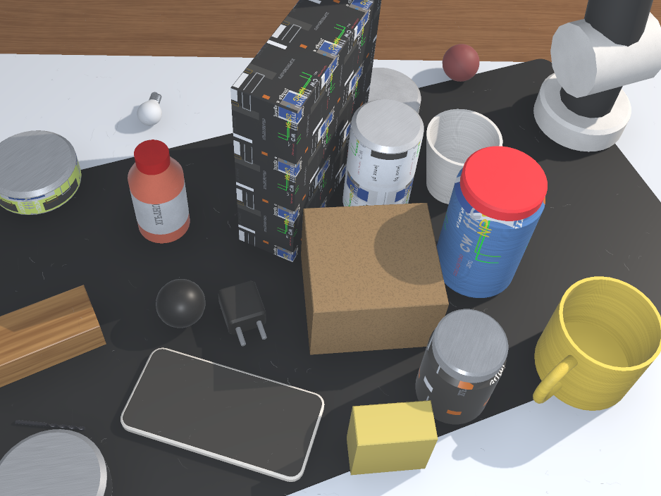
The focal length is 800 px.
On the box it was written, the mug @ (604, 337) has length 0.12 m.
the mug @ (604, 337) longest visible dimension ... 0.12 m
